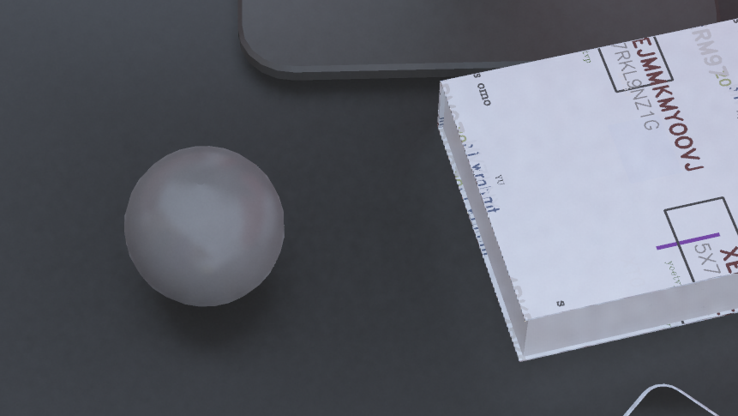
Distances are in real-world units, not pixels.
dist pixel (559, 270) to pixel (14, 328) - 9 inches.
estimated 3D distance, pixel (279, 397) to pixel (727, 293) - 8 inches.
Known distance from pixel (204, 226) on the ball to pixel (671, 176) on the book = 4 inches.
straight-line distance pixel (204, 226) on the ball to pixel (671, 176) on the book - 4 inches.
